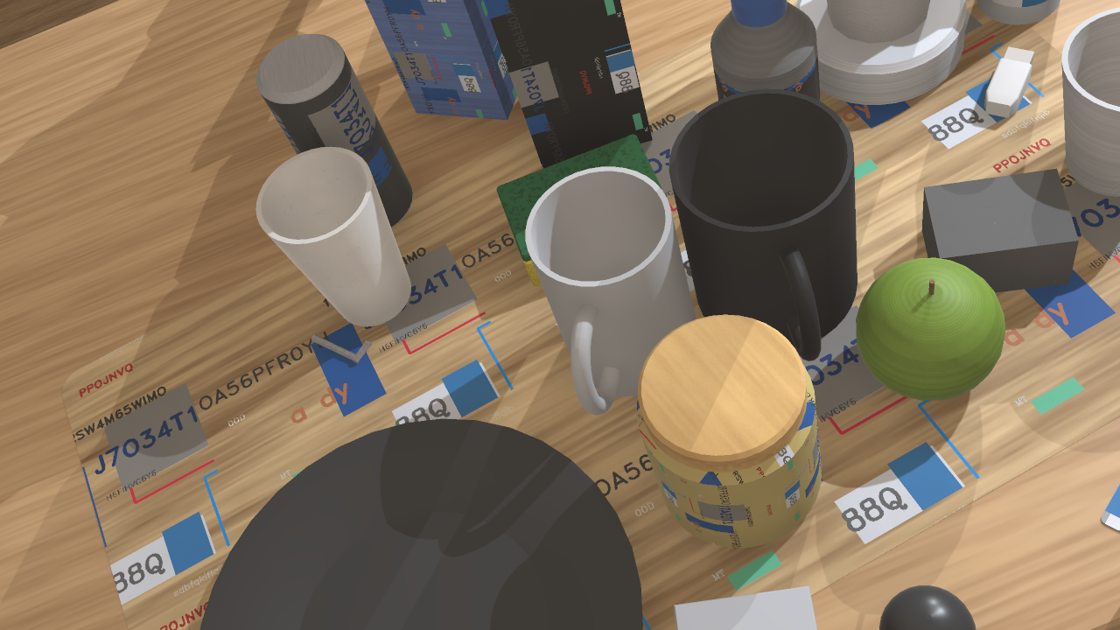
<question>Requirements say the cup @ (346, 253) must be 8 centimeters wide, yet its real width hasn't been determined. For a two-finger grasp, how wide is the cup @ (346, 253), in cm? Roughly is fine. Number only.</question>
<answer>6</answer>
